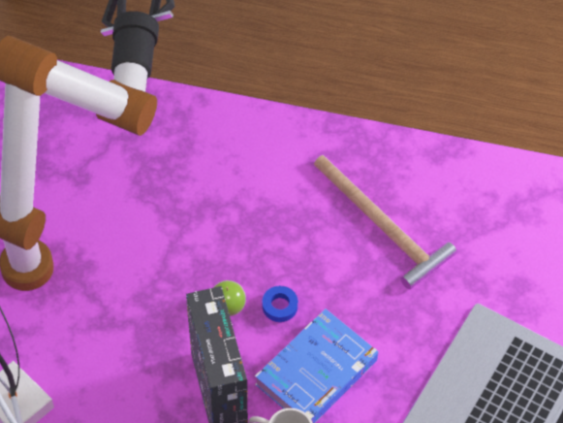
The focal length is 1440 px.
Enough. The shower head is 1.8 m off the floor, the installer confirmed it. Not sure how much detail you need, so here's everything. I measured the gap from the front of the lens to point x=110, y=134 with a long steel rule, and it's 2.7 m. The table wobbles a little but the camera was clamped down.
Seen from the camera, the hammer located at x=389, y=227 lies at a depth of 2.57 m.
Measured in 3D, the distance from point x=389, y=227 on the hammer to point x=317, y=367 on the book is 0.31 m.
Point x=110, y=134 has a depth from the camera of 2.7 m.
